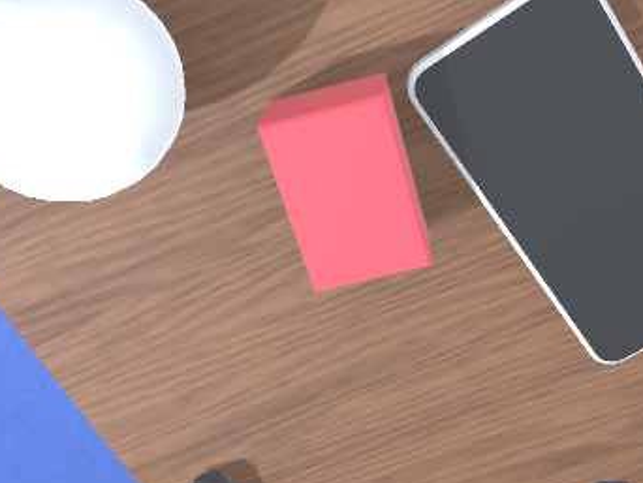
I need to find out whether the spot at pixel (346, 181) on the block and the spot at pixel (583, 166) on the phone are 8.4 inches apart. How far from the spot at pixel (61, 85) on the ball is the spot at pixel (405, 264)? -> Roughly 4.8 inches in a straight line.
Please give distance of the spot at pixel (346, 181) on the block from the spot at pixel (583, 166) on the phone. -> Somewhere around 3.3 inches.
